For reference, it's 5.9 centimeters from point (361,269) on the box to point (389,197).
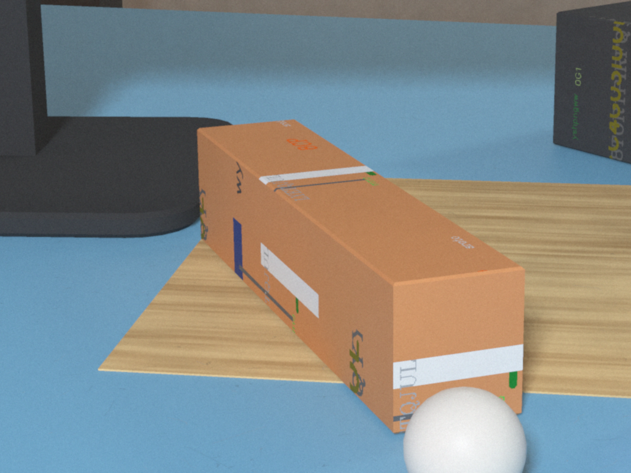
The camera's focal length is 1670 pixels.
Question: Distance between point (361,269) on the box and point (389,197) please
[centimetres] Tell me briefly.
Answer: 5.9 centimeters

